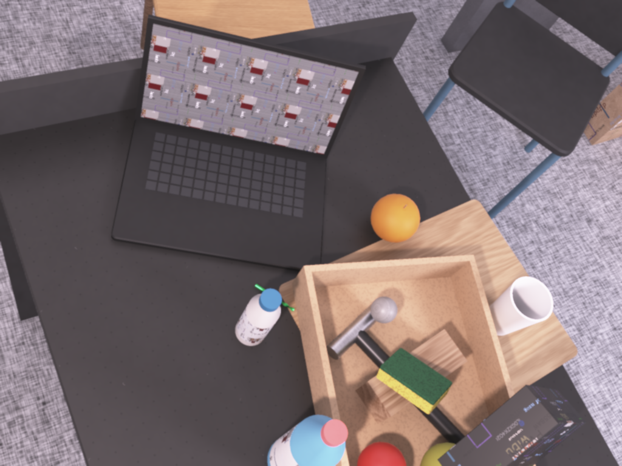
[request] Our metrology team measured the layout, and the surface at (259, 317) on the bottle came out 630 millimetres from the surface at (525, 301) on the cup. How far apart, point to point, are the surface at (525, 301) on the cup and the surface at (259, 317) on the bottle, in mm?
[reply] It comes to 630 mm.
